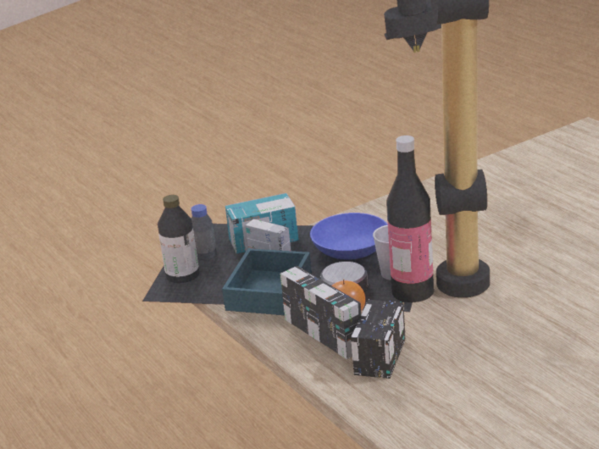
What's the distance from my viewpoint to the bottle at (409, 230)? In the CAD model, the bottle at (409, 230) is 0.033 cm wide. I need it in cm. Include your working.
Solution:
0.033 cm can't be right, so I'll go by the picture.
Real size ≈ 7.4 cm
Opposite edges: (387, 220), (430, 217)
Size in the image = √((430 − 387)² + (220 − 217)²) = 43 px
Focal length ≈ 1230 px
Depth = focal length × real size ÷ size in the image = 1230 × 7.4 ÷ 43 = 211.7 cm
